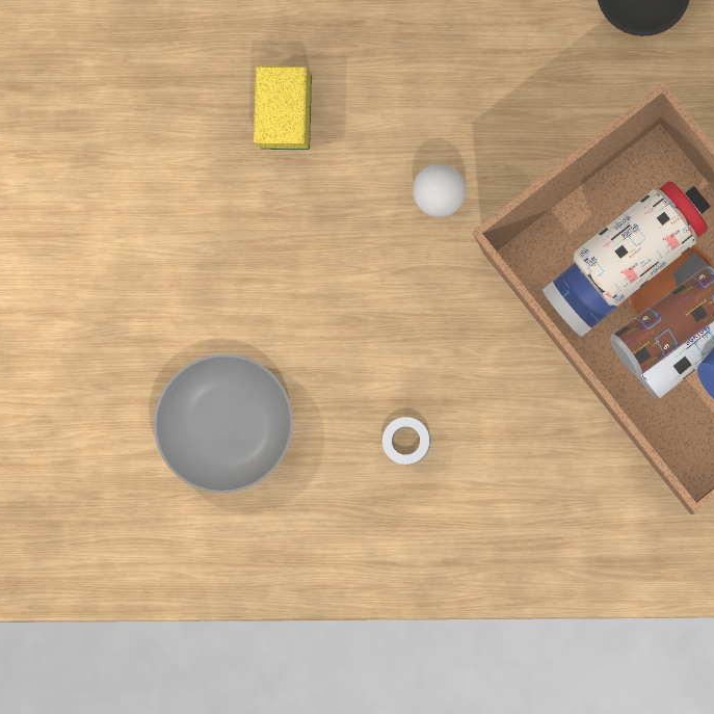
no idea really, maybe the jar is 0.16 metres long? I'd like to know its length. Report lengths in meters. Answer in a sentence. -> The longest visible dimension of the jar is 0.14 metres.
